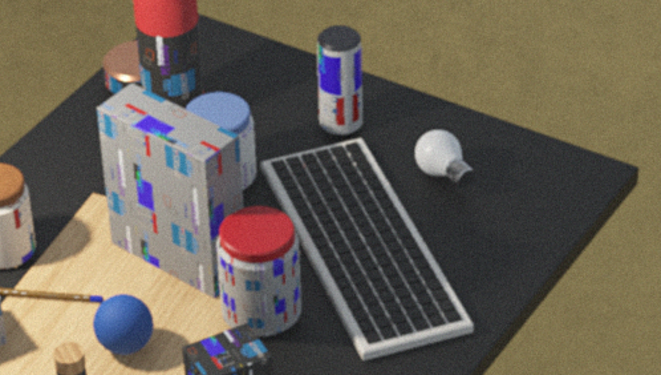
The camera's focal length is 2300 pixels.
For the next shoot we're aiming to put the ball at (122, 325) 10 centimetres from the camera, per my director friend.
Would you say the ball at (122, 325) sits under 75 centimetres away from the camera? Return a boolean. False
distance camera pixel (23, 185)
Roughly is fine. The distance between the lens and pixel (23, 185) is 261 centimetres.
